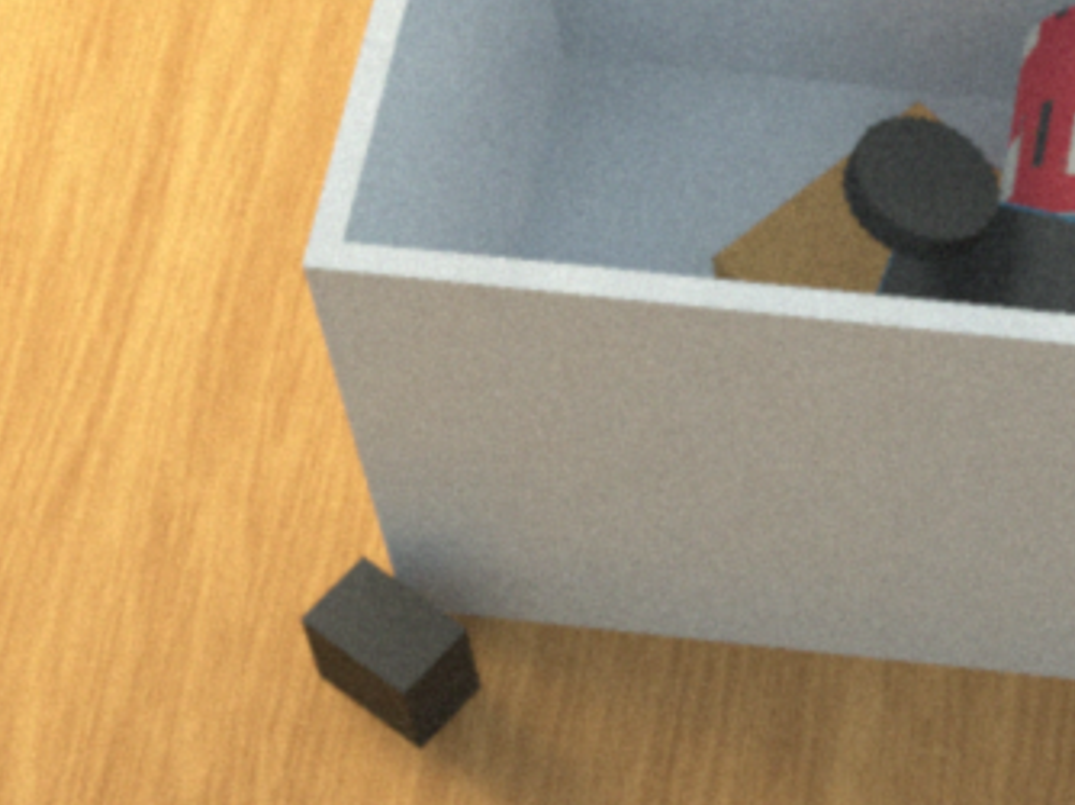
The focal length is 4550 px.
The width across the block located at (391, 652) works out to 0.04 meters.
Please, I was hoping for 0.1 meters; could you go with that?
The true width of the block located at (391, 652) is 0.04 meters.
